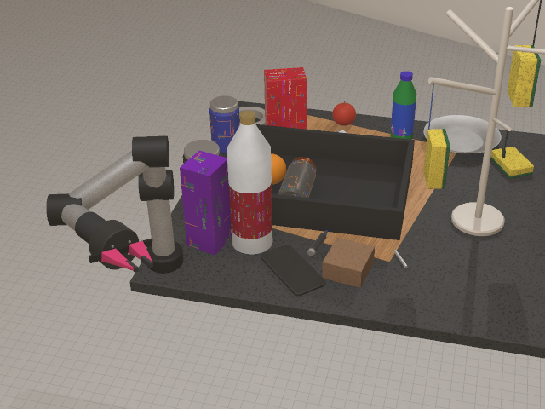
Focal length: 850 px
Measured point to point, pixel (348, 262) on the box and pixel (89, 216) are 52 centimeters apart.
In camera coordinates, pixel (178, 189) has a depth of 338 centimeters.
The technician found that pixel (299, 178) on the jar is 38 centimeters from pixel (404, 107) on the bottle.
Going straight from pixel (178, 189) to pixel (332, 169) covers 143 centimeters.
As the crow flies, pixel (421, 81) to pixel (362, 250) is 255 centimeters.
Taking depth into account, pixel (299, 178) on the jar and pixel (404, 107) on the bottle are 38 centimeters apart.
